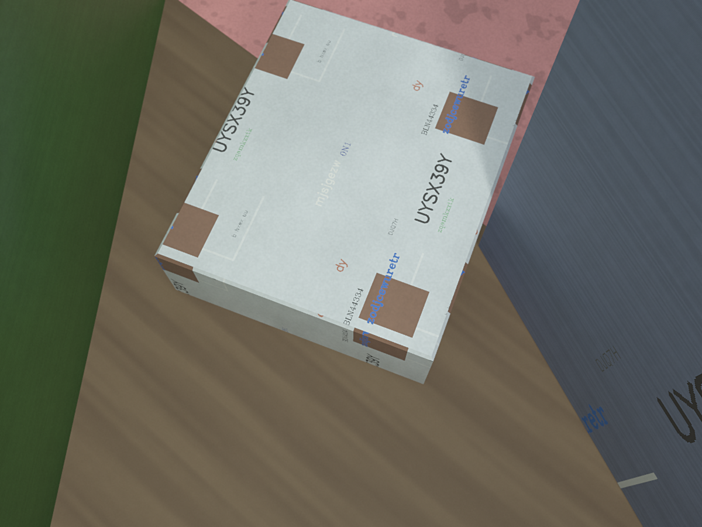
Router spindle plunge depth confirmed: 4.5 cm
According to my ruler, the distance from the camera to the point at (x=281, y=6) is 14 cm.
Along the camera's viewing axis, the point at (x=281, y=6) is 14 cm out.
